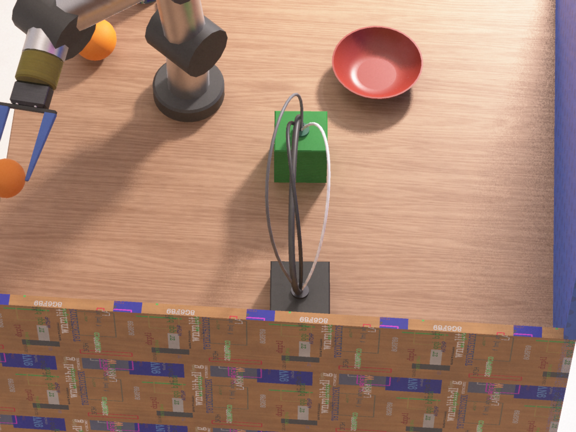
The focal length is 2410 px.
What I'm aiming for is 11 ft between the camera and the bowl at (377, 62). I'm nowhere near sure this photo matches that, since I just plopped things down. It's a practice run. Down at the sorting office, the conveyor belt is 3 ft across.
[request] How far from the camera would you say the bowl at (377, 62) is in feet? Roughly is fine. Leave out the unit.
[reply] 14
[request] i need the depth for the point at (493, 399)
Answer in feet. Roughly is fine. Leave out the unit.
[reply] 13
